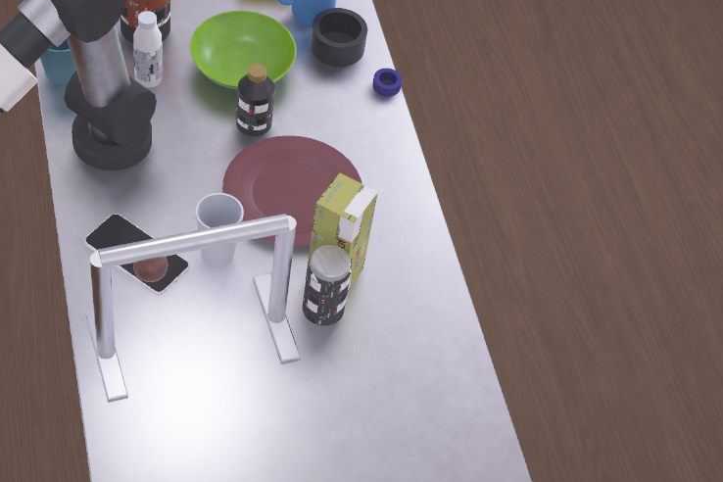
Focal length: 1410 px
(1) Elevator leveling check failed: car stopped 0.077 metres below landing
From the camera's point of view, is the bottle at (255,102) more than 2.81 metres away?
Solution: No
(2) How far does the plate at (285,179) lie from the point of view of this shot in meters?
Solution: 2.32 metres
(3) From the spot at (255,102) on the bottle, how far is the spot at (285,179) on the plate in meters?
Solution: 0.14 metres
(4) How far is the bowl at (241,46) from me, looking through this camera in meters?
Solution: 2.49 metres
